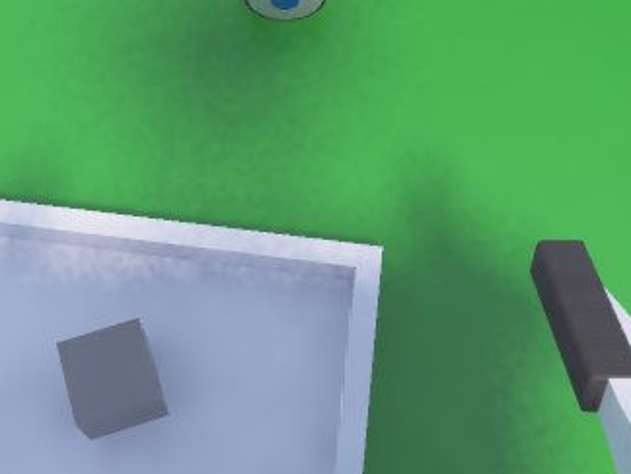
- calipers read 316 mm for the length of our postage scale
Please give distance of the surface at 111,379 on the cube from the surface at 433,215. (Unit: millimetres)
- 106mm
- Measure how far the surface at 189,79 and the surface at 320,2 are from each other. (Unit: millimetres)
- 47mm
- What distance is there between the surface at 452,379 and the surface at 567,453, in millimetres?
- 35mm
